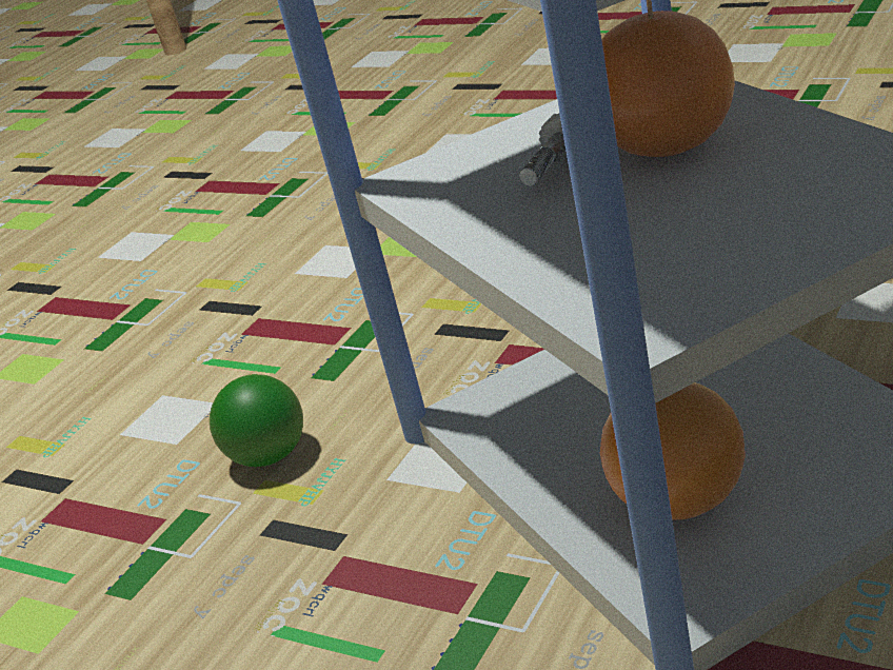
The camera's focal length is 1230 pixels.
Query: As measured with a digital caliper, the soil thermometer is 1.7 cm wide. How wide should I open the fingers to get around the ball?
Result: Approximately 5.5 cm.
